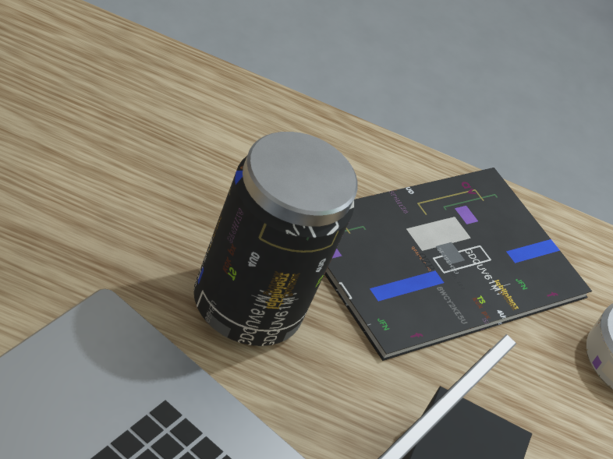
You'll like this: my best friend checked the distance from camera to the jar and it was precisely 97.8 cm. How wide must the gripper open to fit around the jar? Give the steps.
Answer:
Depth = 97.8 cm (from the question)
Edges: (219, 218), (331, 259)
Size in pixels = √((331 - 219)² + (259 - 218)²) = 119 px
Focal length ≈ 1380 px
Physical size = depth · size in pixels / focal length = 97.8 · 119 / 1380 = 8.4 cm
